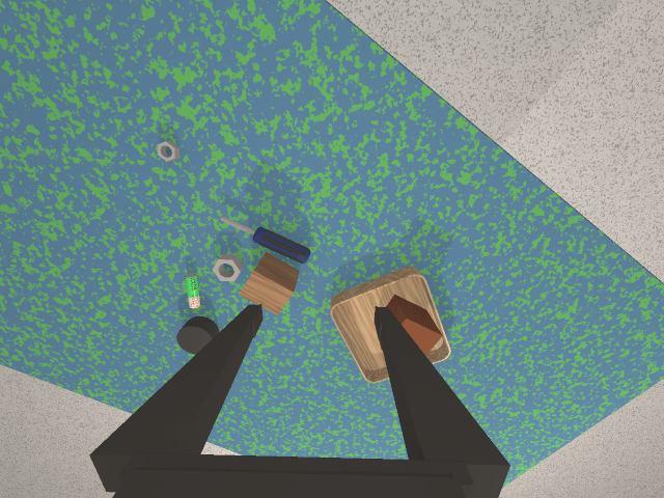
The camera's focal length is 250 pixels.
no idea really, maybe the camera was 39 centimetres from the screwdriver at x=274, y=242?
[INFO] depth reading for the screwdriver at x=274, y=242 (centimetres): 31.3
